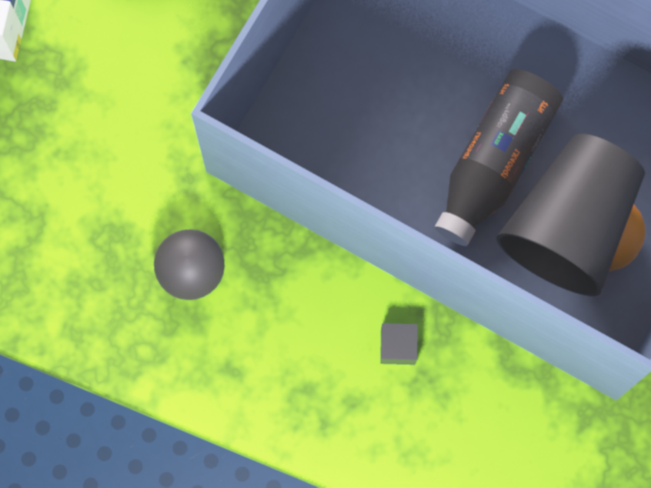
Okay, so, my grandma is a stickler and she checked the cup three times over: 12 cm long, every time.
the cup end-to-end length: 12 cm
